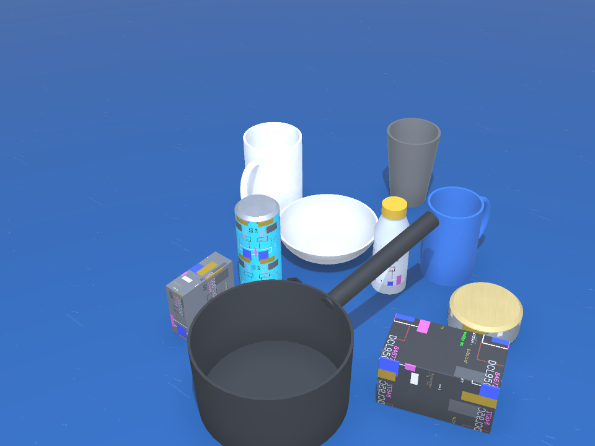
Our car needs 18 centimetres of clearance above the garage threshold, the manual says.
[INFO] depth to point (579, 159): 120 centimetres
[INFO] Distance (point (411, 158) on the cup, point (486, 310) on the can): 26 centimetres
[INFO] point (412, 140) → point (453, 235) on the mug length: 23 centimetres
